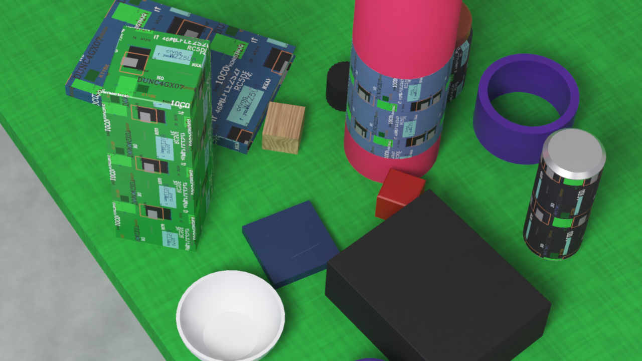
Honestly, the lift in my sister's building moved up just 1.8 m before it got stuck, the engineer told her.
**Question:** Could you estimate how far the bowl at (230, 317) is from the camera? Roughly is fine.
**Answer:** 1.5 m

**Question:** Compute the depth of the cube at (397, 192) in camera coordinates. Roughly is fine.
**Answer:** 1.6 m

